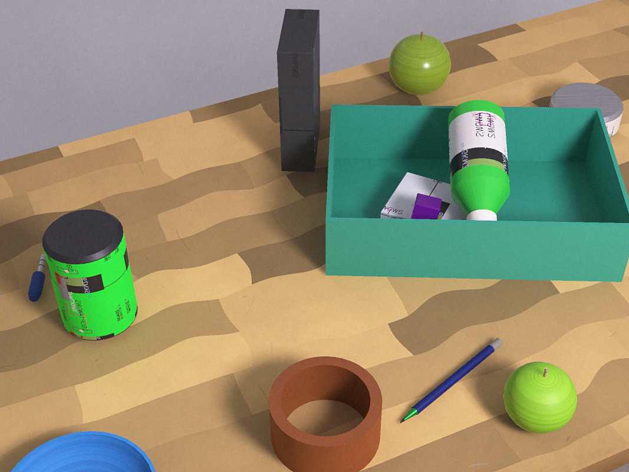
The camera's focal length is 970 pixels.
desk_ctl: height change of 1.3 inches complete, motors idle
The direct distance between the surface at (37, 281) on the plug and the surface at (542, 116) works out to 22.7 inches.
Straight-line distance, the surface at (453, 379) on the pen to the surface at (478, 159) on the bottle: 9.3 inches.
